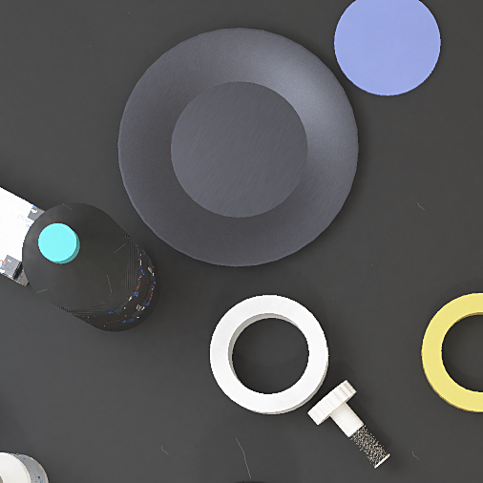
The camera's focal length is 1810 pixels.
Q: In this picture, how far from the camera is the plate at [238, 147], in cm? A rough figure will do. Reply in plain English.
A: The camera depth at the plate at [238, 147] is 174 cm.
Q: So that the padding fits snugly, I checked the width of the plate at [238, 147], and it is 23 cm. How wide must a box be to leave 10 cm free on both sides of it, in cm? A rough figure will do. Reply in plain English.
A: That comes to 43 cm.
